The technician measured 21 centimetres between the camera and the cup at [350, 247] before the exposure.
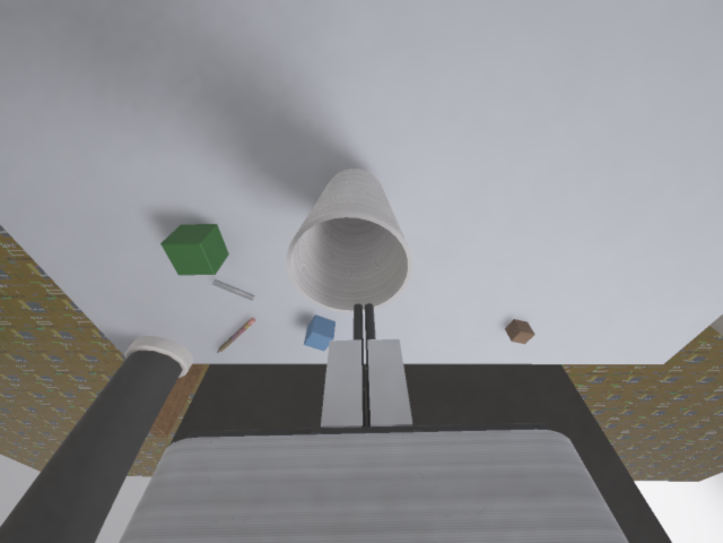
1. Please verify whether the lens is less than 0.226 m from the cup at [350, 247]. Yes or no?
Yes
